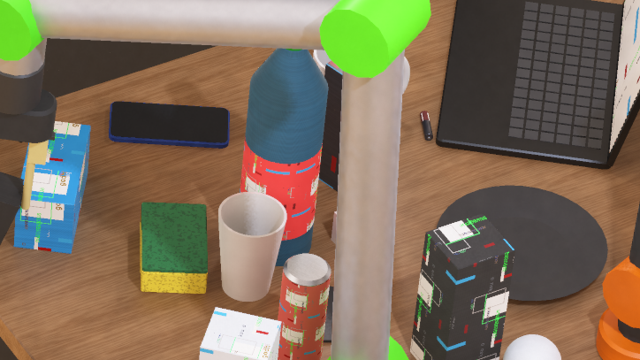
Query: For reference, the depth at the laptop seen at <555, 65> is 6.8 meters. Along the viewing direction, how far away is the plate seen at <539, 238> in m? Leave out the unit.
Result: 6.5
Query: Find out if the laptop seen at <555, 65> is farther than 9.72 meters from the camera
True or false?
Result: false
